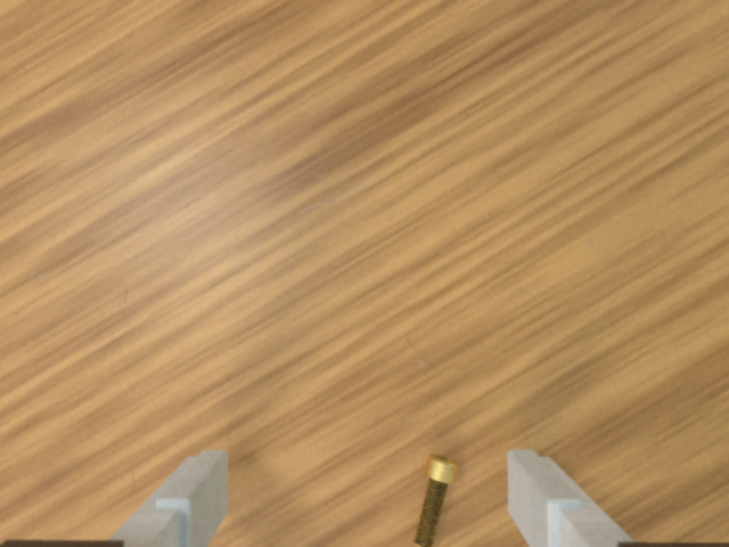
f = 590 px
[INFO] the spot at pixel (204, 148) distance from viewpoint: 6.1 inches
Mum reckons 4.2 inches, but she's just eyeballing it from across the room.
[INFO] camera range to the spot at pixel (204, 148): 6.1 inches
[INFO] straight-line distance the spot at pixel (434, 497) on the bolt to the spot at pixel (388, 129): 3.7 inches
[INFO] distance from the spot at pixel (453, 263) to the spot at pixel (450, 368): 1.1 inches
